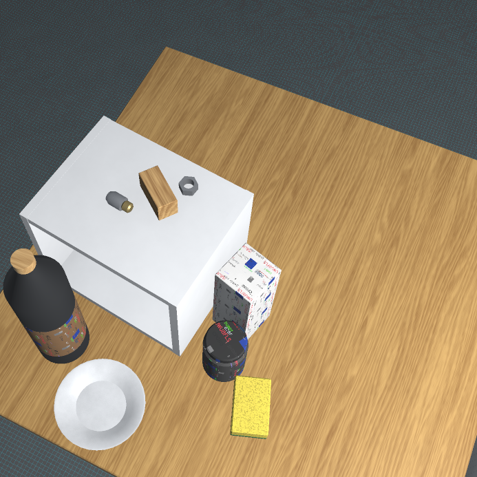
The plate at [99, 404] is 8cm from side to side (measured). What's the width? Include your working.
Real span ≈ 8.0 cm, as given
So the width is 8.0 cm.
